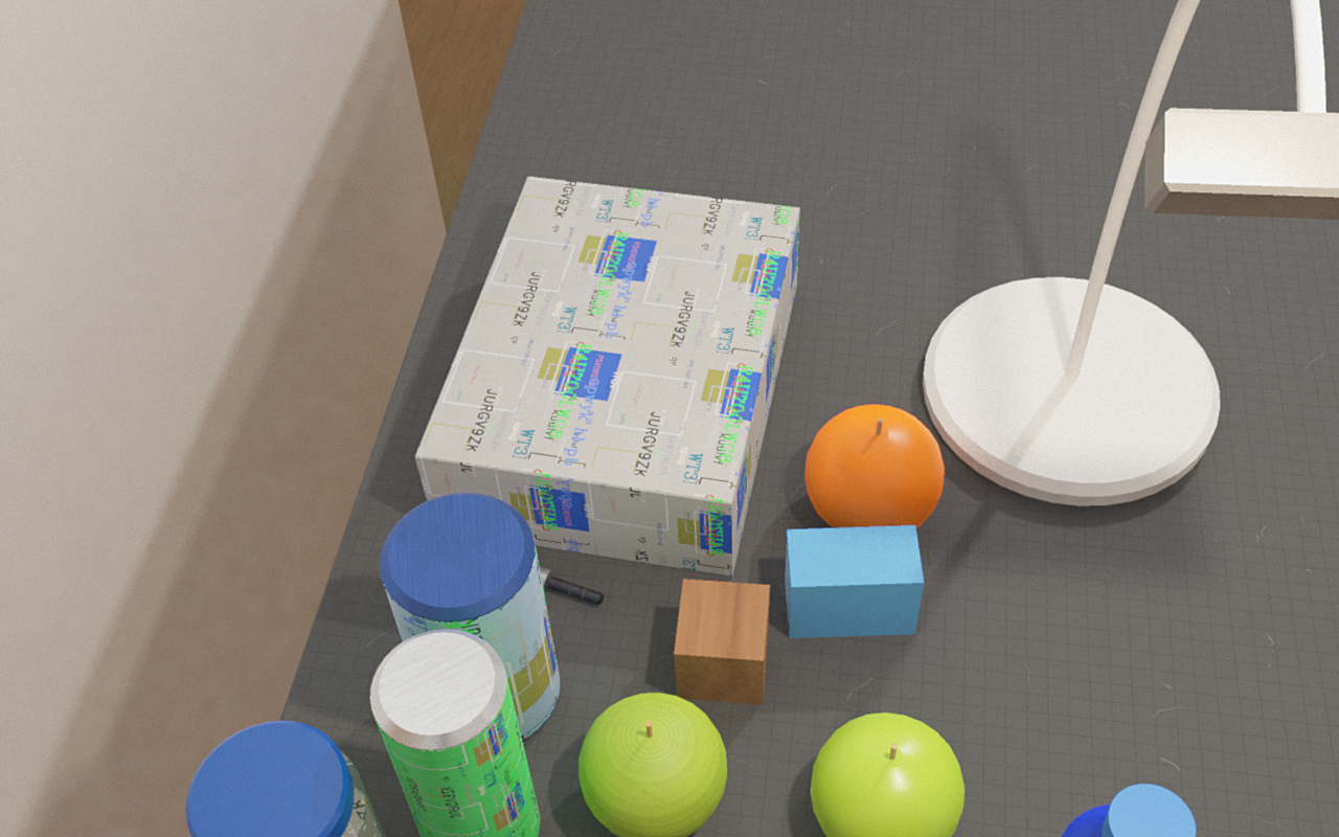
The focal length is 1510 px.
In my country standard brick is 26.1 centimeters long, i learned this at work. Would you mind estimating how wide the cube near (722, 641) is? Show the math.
Distance: about 69.9 cm
Endpoints: (676, 638), (767, 645)
Size in pixels = sqrt((767 - 676)^2 + (645 - 638)^2) = 91 px
Physical size = distance * size in pixels / focal length = 69.9 * 91 / 1510 = 4.2 cm
